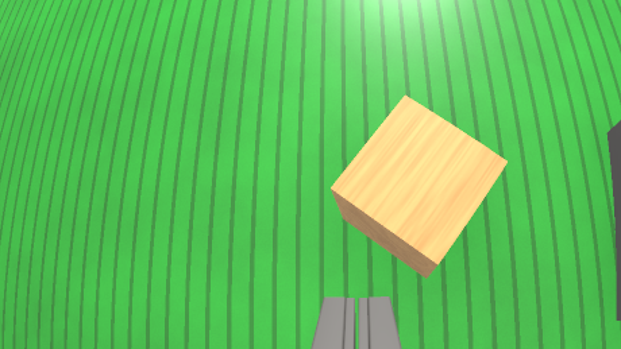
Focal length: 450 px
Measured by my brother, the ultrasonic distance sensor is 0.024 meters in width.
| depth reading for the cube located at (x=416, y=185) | 0.15 meters |
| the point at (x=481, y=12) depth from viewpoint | 0.222 meters |
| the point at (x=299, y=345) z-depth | 0.181 meters |
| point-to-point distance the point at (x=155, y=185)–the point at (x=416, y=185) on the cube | 0.134 meters |
